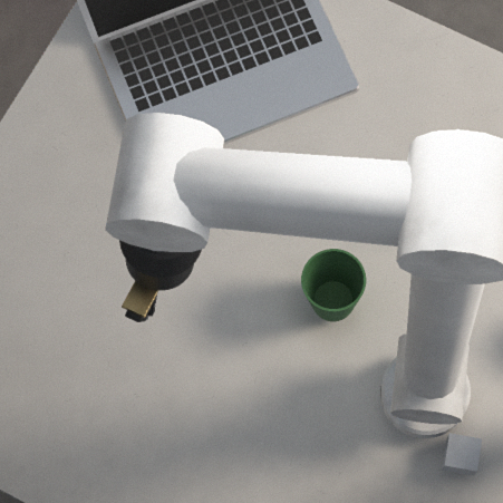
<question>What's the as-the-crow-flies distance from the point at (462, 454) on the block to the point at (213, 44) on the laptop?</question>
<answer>It comes to 0.64 m.</answer>
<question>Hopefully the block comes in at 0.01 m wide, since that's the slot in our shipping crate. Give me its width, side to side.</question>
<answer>Maybe 0.04 m.</answer>
